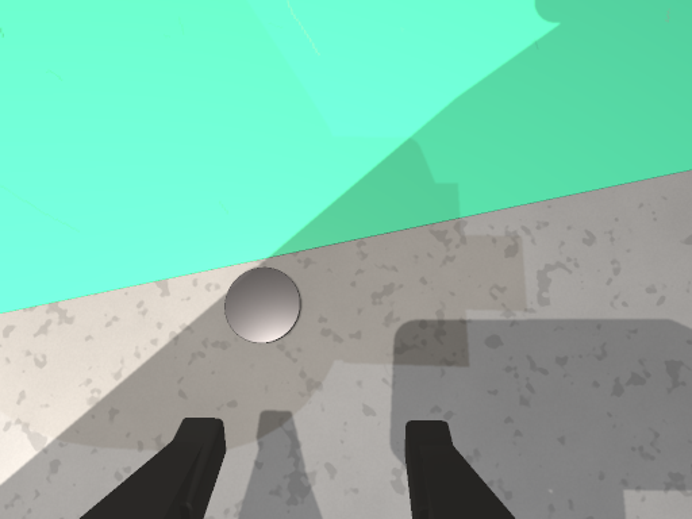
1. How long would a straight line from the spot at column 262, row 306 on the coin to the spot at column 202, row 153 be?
6.1 cm.
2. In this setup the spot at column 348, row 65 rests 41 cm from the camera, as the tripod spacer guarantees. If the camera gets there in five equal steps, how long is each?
8.2 cm.
